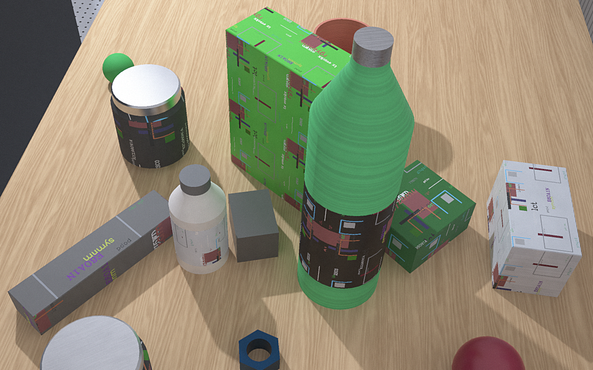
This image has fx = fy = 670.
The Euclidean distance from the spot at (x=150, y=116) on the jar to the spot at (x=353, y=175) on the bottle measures 0.309 m.
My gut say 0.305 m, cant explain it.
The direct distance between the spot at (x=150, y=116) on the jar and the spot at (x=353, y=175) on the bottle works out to 0.309 m.
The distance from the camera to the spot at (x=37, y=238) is 0.748 m.
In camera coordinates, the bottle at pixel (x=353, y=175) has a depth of 0.55 m.
